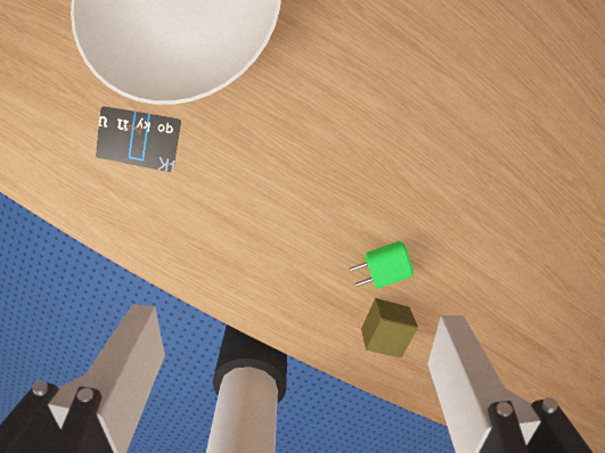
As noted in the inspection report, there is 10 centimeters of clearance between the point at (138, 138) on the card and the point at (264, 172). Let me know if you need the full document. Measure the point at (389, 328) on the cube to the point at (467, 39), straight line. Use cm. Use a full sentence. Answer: Measured in 3D, the distance from the point at (389, 328) on the cube to the point at (467, 39) is 23 cm.
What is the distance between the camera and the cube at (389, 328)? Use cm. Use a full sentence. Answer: The z-distance from the camera to the cube at (389, 328) is 31.8 cm.
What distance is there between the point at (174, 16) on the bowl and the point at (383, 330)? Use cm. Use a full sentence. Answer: Taking depth into account, the point at (174, 16) on the bowl and the point at (383, 330) are 28.4 cm apart.
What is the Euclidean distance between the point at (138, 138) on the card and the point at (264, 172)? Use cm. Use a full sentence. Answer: The vector from the point at (138, 138) on the card to the point at (264, 172) has a length of 10 cm.
